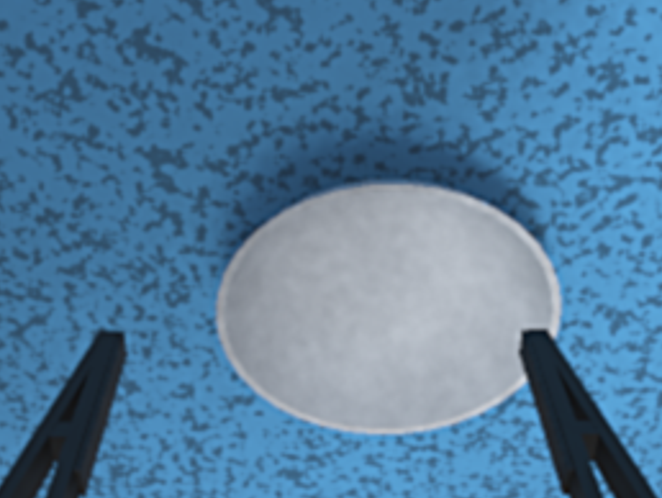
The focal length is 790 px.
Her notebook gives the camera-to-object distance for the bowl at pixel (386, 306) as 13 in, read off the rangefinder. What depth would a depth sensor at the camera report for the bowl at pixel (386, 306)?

13 in.

